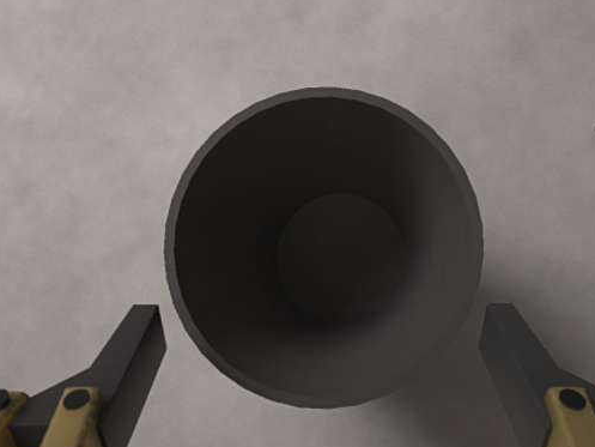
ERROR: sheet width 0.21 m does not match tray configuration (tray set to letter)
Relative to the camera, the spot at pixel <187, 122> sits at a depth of 0.228 m.
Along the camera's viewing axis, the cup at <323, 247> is 0.205 m out.
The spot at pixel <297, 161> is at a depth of 0.171 m.
